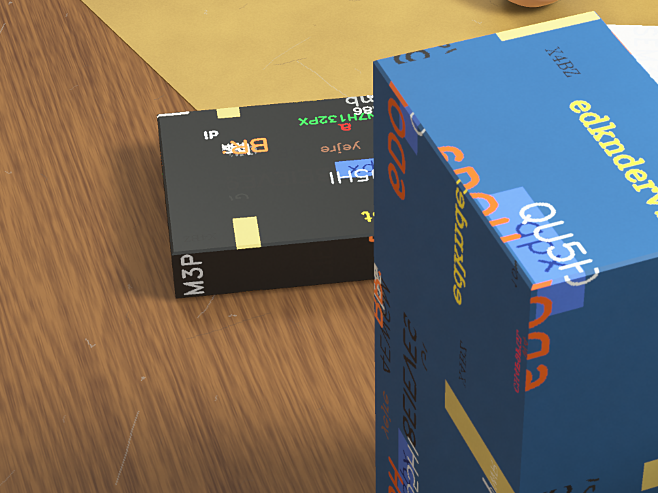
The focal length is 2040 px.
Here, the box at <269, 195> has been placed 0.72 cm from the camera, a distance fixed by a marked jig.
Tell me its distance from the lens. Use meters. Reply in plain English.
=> That 0.72 cm doesn't fit this picture. I'd estimate 0.717 m.
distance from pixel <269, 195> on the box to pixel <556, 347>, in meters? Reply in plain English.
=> Approximately 0.262 m.
